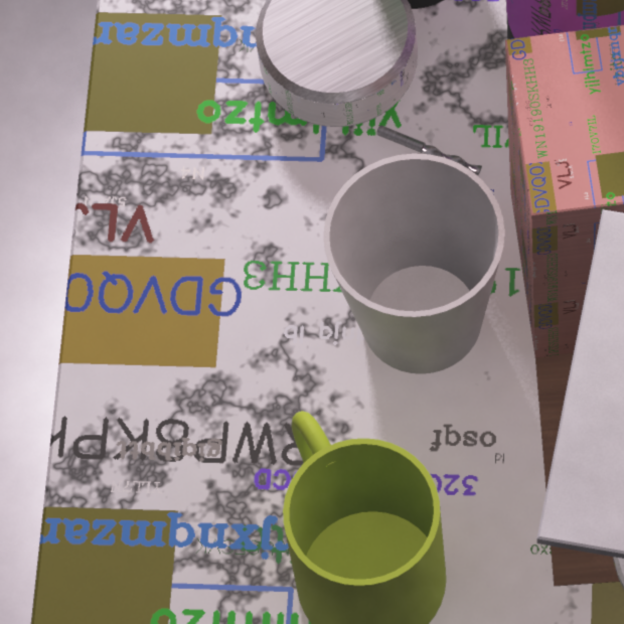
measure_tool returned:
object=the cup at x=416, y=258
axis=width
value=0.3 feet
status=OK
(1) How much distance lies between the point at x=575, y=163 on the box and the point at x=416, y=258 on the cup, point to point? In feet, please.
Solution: about 0.6 feet
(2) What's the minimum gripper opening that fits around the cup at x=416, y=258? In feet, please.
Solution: 0.3 feet
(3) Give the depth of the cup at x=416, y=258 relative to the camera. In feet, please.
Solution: about 6.4 feet
